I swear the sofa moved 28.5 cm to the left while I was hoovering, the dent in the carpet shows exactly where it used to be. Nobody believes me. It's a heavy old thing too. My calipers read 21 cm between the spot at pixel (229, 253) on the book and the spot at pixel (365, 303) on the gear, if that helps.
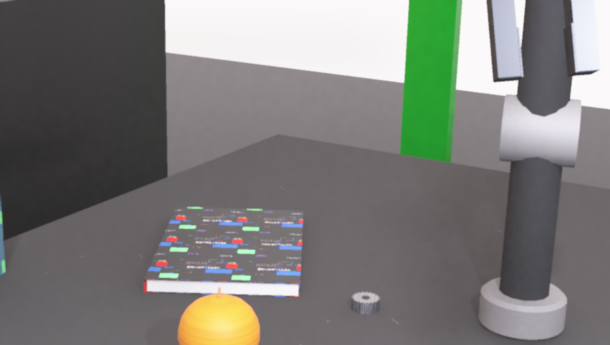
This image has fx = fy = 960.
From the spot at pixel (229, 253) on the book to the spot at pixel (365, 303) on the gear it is 21 cm.
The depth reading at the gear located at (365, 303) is 107.1 cm.
